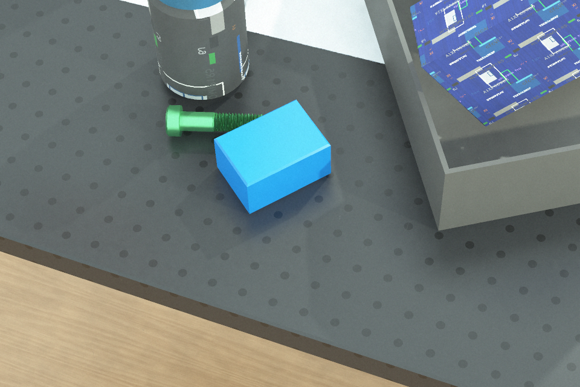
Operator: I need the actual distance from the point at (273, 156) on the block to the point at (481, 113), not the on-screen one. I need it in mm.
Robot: 158
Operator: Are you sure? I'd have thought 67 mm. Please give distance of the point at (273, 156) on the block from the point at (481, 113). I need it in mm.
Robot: 158
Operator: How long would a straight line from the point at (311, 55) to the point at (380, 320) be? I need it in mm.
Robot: 254
